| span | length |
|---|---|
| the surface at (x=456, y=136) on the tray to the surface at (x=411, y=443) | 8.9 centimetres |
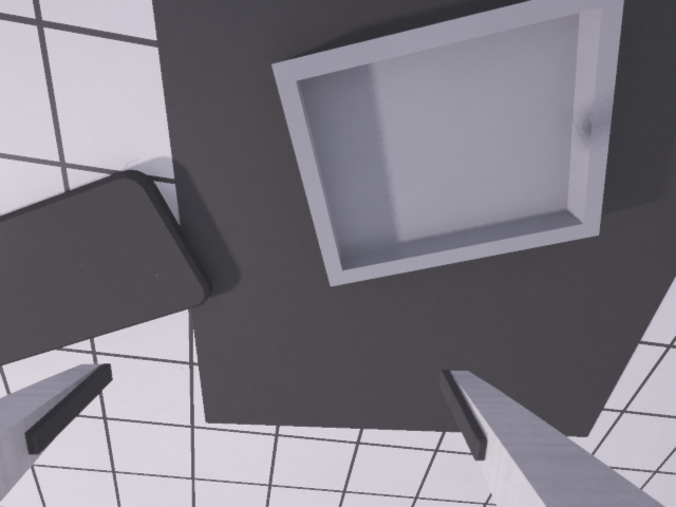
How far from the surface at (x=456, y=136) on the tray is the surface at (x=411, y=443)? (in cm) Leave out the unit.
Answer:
8.9
